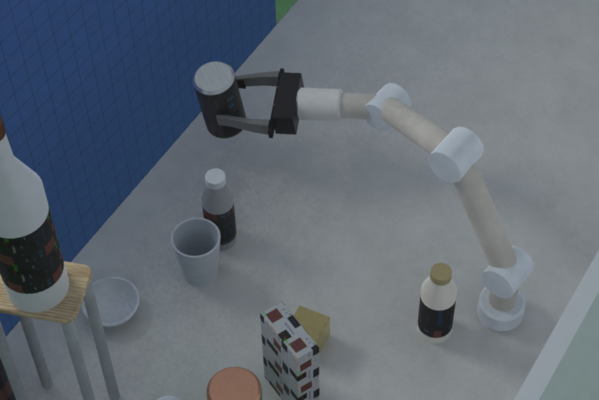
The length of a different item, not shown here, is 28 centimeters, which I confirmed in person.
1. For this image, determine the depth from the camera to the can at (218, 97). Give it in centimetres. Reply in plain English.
It's 198 centimeters away.
